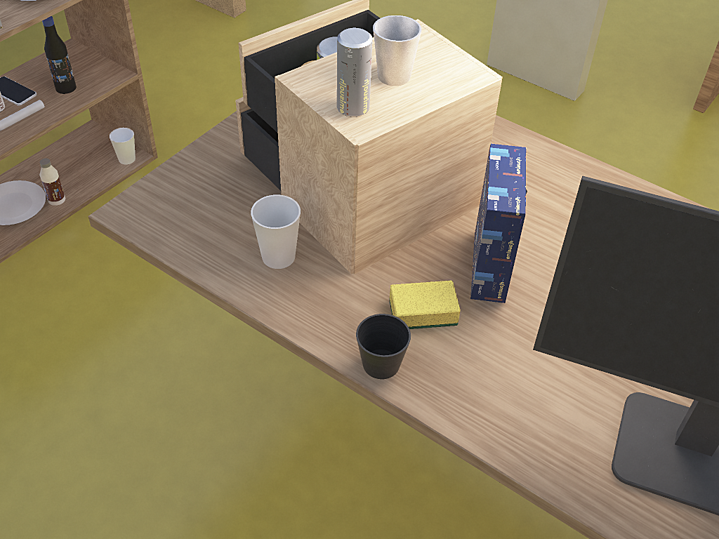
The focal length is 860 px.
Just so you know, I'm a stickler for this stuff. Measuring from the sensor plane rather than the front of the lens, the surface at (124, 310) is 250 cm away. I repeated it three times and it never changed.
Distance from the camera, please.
250 cm
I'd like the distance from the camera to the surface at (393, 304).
around 150.5 cm
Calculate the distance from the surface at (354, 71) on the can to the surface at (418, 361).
around 49.3 cm
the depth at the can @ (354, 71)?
around 135.7 cm
